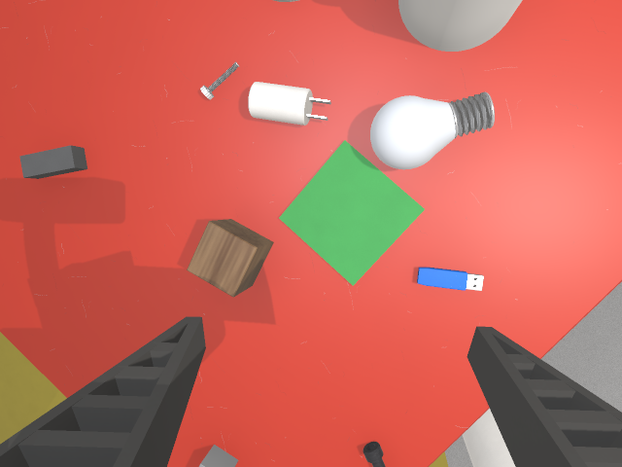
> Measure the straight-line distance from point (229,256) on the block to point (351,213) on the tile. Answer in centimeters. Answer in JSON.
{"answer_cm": 10.4}
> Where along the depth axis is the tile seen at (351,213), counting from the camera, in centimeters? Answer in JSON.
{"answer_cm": 29.9}
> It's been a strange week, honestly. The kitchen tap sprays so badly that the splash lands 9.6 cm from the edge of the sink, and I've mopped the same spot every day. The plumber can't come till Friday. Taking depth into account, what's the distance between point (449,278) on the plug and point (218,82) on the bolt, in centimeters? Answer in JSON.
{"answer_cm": 25}
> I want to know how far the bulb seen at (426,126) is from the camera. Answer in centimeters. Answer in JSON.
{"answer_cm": 23.9}
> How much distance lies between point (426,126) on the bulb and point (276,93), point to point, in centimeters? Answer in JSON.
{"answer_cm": 11.6}
